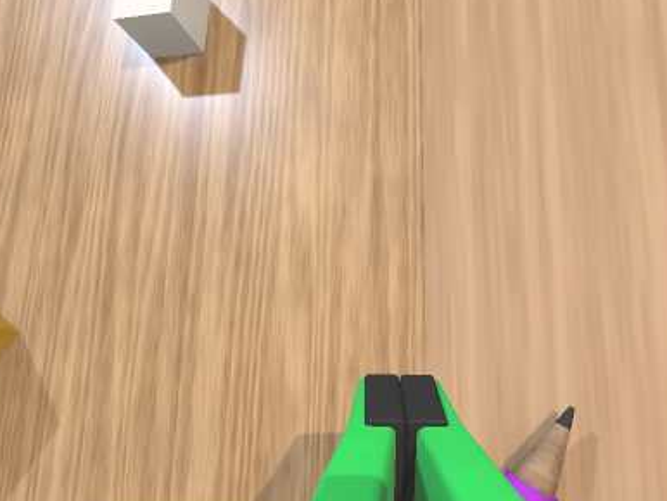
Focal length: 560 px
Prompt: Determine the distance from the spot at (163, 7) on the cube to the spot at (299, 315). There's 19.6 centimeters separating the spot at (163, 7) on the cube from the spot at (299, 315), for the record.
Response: I get 19.6 centimeters.

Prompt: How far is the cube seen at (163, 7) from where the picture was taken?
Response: Depth: 34.1 centimeters.

